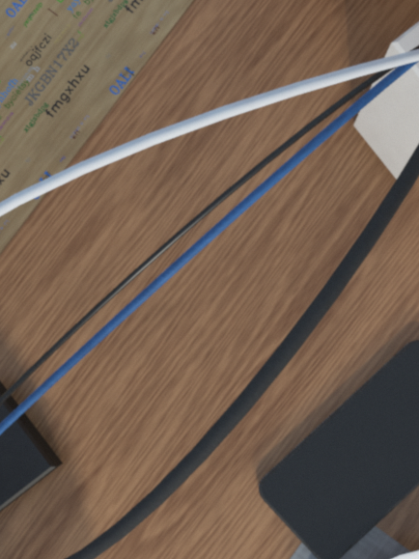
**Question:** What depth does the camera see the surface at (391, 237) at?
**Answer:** 22.2 inches.

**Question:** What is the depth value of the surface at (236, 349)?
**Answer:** 22 inches.

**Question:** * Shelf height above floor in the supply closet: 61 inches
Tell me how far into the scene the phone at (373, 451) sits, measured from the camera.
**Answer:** 21.2 inches.

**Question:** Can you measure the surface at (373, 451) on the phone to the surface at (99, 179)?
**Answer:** 10.8 inches.

